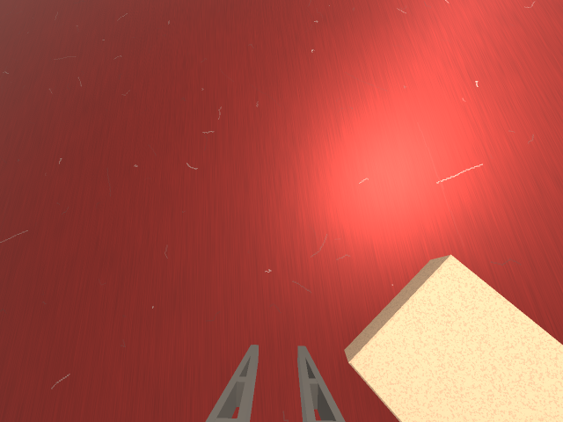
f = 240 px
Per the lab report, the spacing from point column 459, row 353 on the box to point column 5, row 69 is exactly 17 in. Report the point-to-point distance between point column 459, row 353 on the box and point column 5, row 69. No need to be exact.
17 in
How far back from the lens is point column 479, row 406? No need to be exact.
4 in
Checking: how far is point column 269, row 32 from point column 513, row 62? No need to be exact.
7 in
